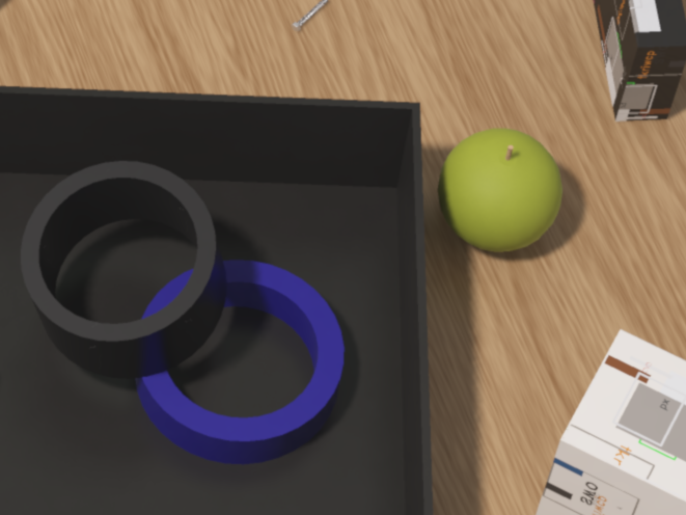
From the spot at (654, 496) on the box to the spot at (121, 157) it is 37.1 centimeters.
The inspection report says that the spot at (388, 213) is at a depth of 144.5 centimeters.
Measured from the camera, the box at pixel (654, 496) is 119 centimeters away.
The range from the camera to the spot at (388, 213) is 144.5 centimeters.
